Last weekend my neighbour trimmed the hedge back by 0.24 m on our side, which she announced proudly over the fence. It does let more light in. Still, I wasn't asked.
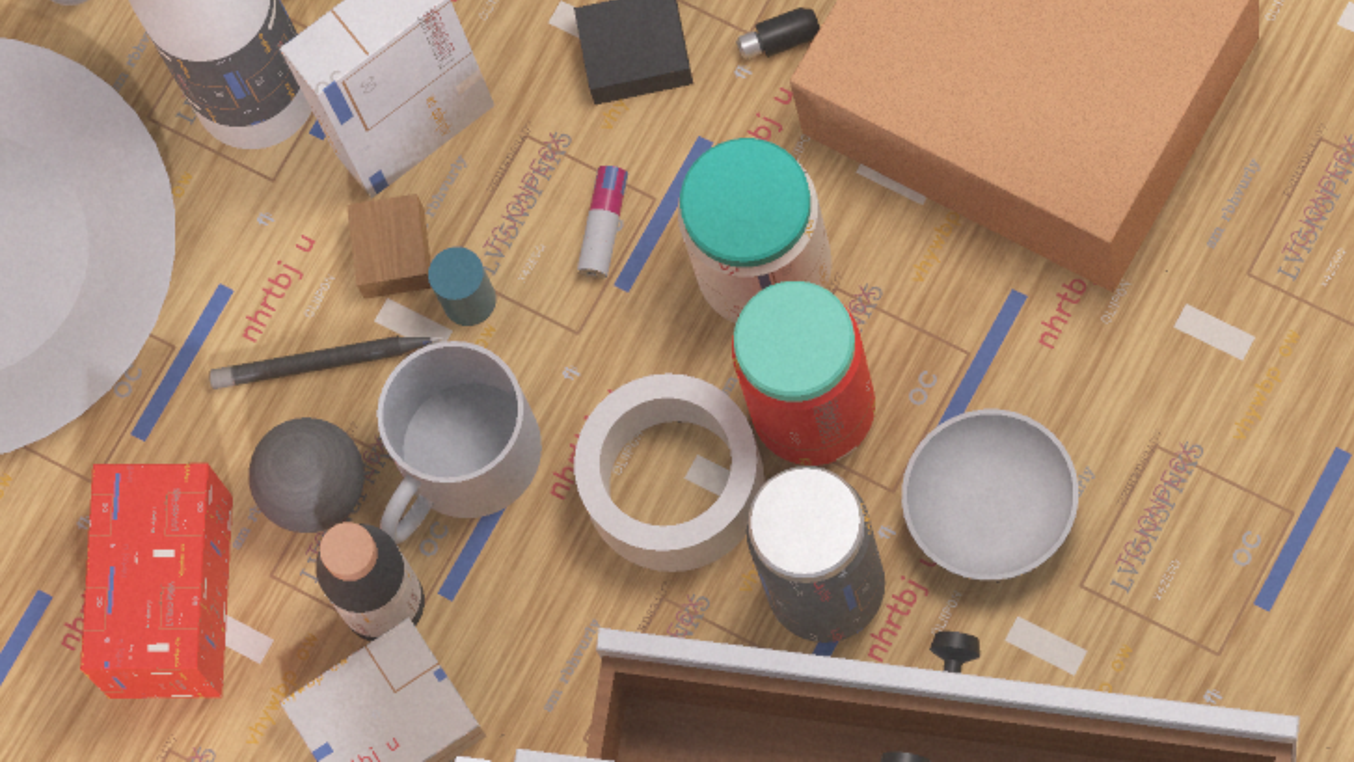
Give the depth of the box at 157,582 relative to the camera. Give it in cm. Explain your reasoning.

Physical size ≈ 13.4 cm
Endpoints: (150, 698), (162, 465)
Apparent size = √((162 − 150)² + (698 − 465)²) = 233 px
Focal length ≈ 4840 px
Depth = focal length × physical size ÷ apparent size = 4840 × 13.4 ÷ 233 = 278.4 cm
